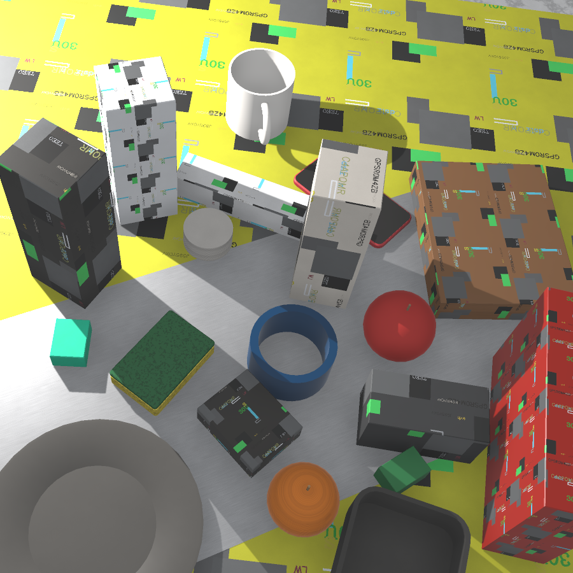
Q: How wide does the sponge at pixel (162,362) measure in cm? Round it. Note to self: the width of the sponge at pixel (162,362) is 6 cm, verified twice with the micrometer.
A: That's given as 6 cm.
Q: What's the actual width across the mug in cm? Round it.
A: 7 cm wide.
